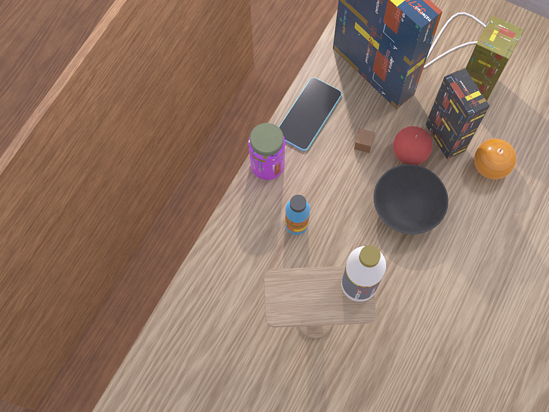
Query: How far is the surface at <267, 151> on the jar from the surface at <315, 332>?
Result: 34.6 cm
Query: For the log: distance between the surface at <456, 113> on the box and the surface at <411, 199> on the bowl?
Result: 19.9 cm
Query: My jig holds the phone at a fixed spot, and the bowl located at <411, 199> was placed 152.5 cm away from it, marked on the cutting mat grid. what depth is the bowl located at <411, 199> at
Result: 152.5 cm
